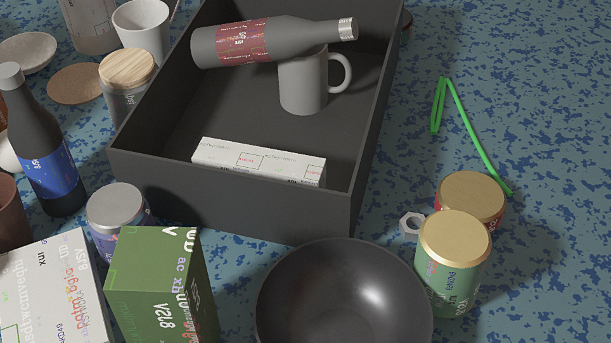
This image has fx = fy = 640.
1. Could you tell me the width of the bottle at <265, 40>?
57 millimetres.
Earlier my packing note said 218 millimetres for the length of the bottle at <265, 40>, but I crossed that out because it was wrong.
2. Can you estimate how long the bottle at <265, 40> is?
236 millimetres.
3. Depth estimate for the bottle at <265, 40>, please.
848 millimetres.
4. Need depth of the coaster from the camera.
1042 millimetres.
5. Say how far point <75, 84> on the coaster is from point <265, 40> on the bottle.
371 millimetres.
